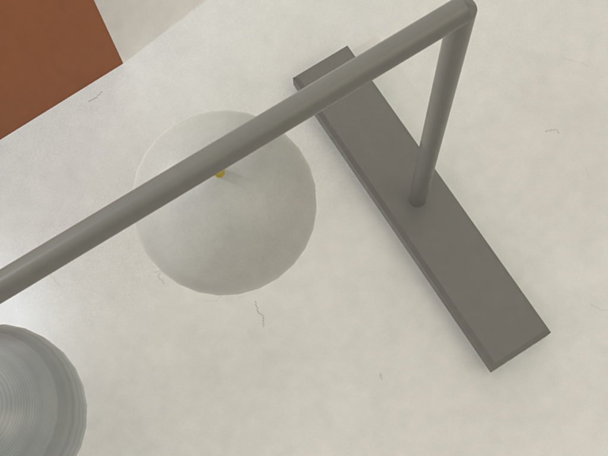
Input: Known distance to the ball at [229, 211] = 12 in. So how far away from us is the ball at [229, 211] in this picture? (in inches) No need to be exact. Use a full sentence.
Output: Seen from the camera, the ball at [229, 211] lies at a depth of 12 in.
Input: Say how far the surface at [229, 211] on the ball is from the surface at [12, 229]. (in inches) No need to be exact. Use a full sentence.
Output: From the surface at [229, 211] on the ball to the surface at [12, 229] it is 9 in.
